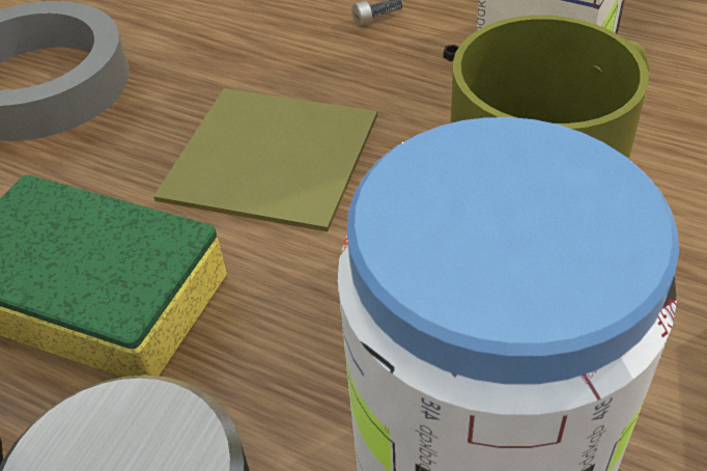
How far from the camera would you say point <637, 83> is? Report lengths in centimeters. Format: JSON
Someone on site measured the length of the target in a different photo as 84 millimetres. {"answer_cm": 30.5}
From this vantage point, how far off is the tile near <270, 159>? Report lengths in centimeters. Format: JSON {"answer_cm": 43.1}
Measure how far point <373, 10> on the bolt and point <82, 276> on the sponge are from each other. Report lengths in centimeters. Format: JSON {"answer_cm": 26.2}
